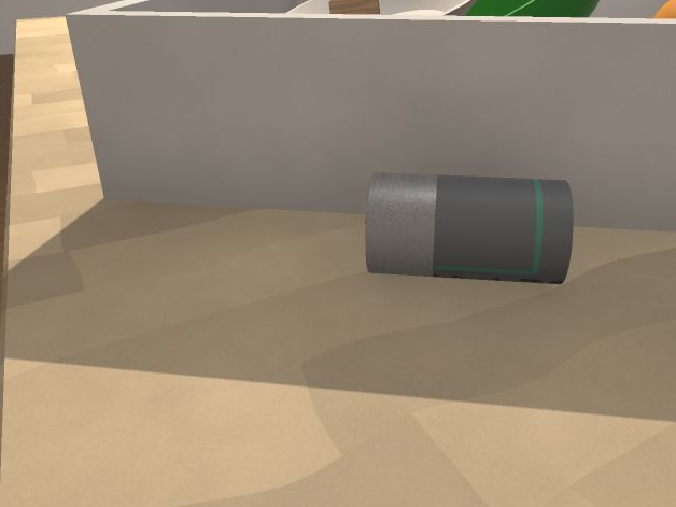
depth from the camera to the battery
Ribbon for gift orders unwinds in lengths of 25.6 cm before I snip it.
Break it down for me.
Physical size ≈ 6.0 cm
Opposite edges: (366, 222), (571, 232)
Apparent size = √((571 - 366)² + (232 - 222)²) = 205 px
Focal length ≈ 620 px
Depth = focal length × physical size / apparent size = 620 × 6.0 / 205 = 18.1 cm
